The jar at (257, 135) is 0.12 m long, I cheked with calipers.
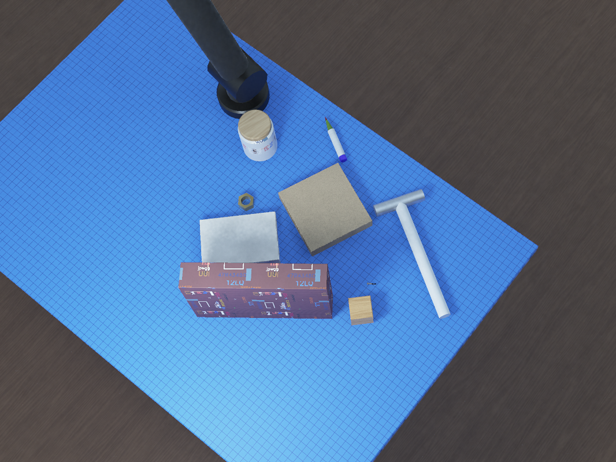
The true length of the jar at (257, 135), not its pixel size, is 0.12 m.
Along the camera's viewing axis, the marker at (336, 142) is 2.22 m out.
